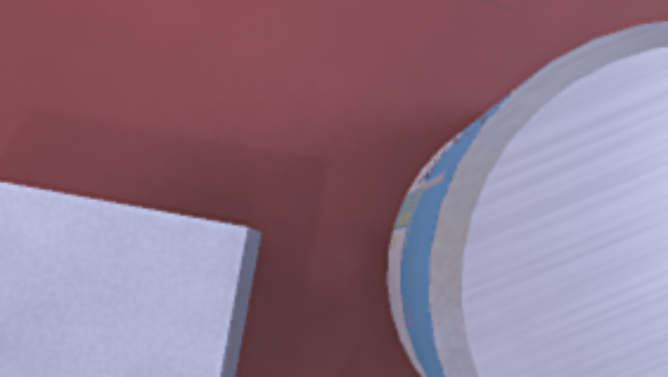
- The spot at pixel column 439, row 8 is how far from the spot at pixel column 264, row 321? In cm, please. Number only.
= 7.9
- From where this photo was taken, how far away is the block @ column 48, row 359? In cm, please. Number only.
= 22.7
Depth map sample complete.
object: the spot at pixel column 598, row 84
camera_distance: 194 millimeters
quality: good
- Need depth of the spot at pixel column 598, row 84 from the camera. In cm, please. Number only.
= 19.4
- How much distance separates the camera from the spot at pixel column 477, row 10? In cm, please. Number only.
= 31.4
